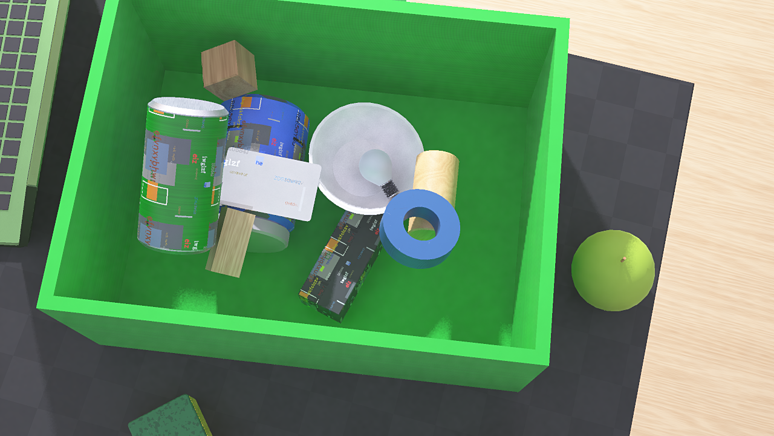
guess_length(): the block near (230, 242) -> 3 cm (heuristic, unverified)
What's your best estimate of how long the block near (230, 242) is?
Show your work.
Depth ≈ 81.2 cm
Opposite edges: (222, 273), (238, 210)
Apparent span = √((238 − 222)² + (273 − 210)²) = 65 px
Focal length ≈ 940 px
Physical span = depth × apparent span ÷ focal length = 81.2 × 65 ÷ 940 = 5.6 cm
